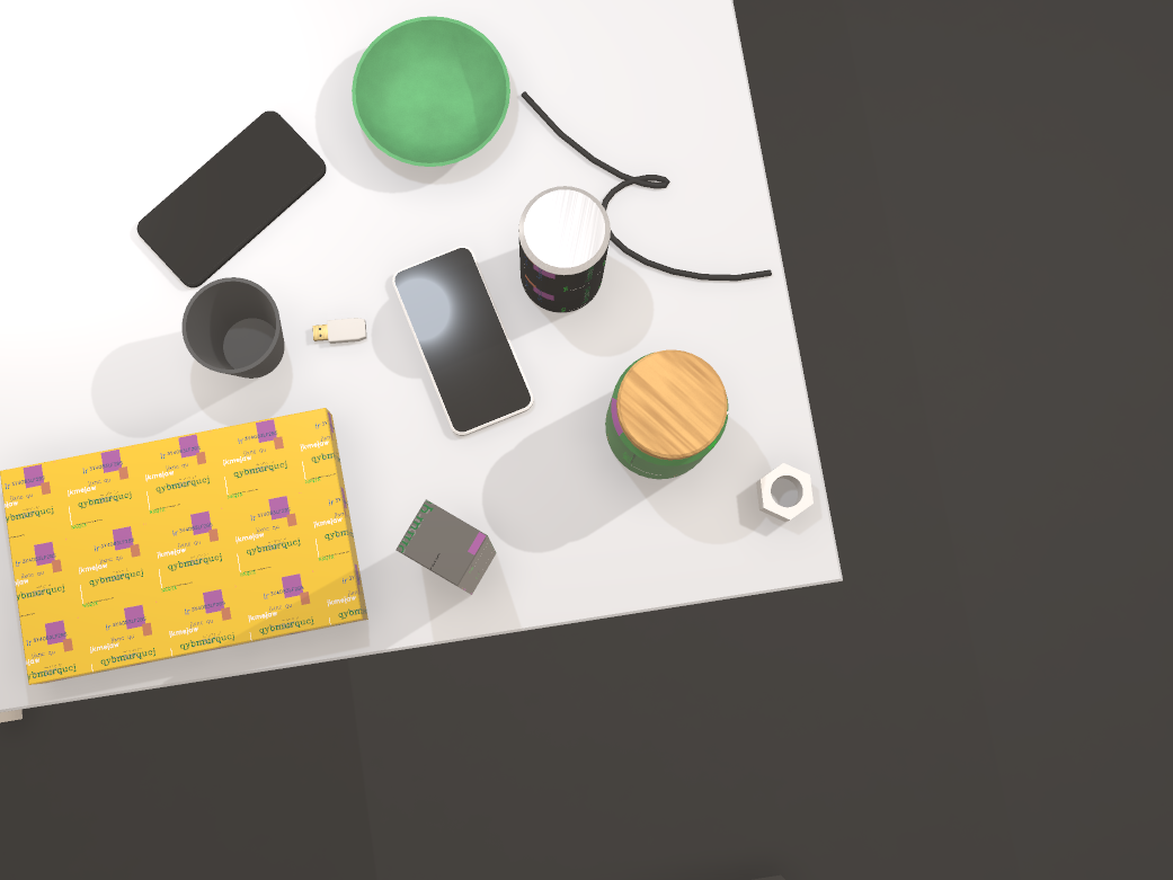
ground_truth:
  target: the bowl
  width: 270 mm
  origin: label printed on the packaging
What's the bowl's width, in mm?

270 mm

